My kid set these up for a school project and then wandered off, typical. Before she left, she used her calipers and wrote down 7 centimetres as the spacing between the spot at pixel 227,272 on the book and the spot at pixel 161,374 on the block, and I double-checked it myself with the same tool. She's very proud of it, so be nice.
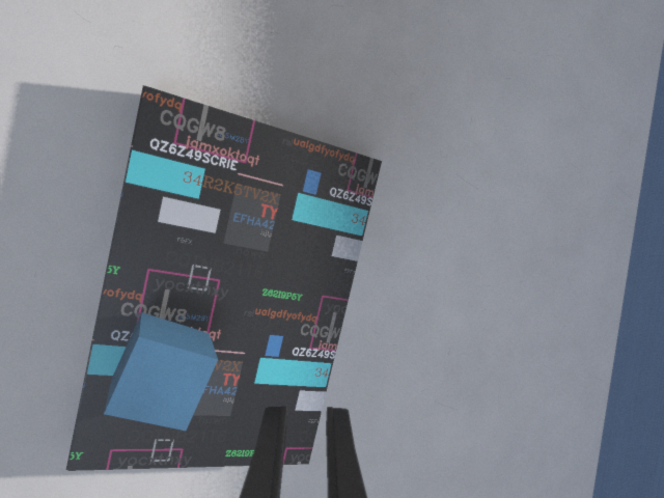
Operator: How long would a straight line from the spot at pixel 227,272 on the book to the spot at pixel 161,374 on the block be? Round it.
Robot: 7 centimetres
